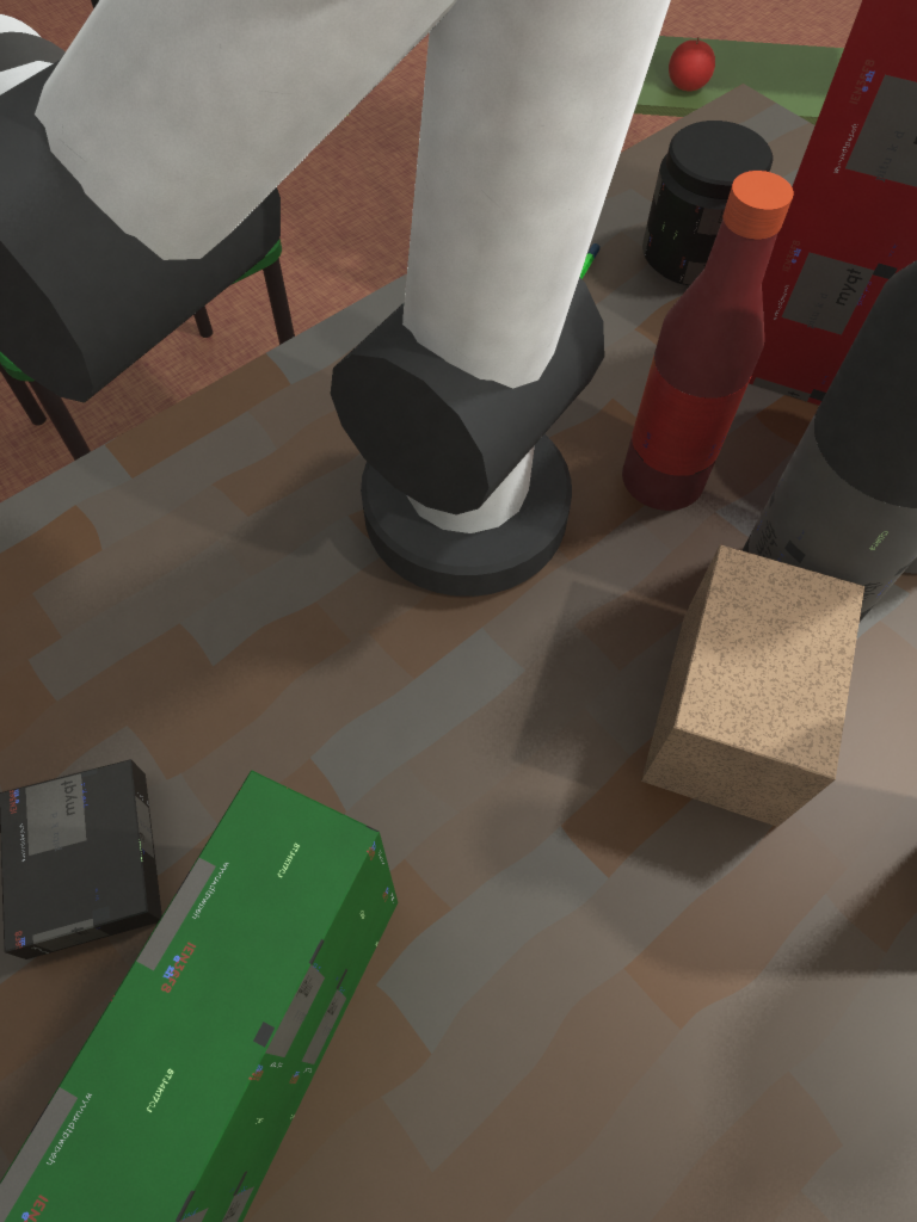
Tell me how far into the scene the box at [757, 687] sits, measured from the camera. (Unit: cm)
Approximately 46 cm
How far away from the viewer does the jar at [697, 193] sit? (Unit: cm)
Approximately 66.3 cm
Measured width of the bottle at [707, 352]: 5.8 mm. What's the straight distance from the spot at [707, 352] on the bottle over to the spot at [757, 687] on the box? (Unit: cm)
Approximately 19.1 cm
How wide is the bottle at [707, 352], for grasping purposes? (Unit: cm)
Roughly 5.8 cm. The 5.8 mm figure must have the wrong number or unit.
